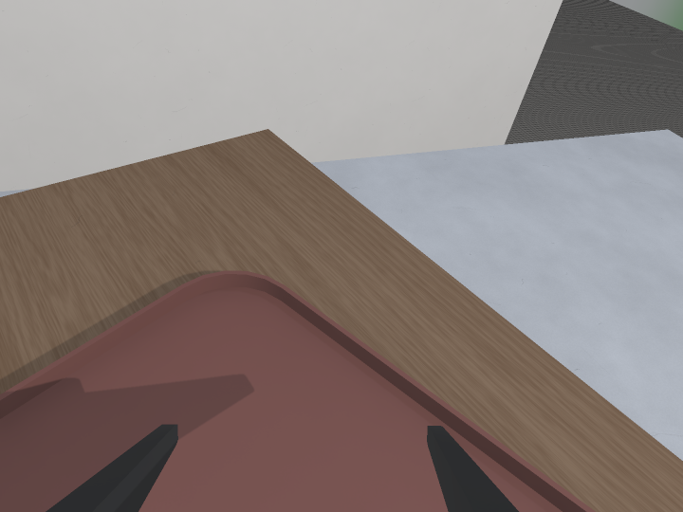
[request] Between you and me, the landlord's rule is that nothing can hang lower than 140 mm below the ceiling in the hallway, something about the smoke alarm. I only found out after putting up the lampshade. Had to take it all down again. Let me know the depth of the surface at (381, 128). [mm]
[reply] 647 millimetres
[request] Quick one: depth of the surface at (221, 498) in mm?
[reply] 175 millimetres
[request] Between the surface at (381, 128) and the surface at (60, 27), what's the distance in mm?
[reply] 388 millimetres
